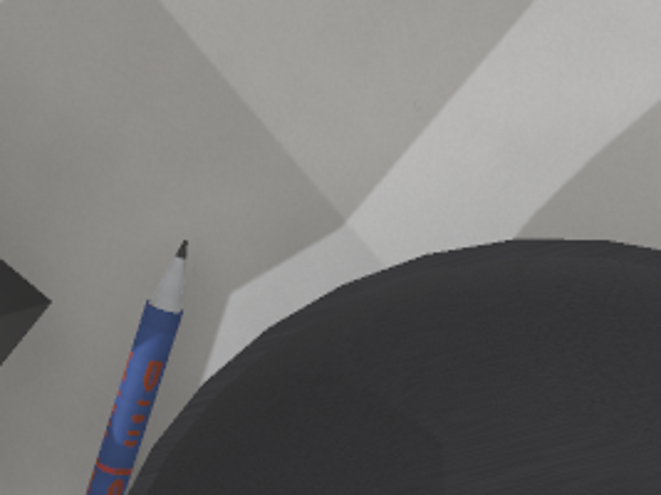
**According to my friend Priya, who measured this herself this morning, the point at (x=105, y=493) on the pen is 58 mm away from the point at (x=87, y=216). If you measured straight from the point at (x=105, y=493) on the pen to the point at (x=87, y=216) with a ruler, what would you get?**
58 mm

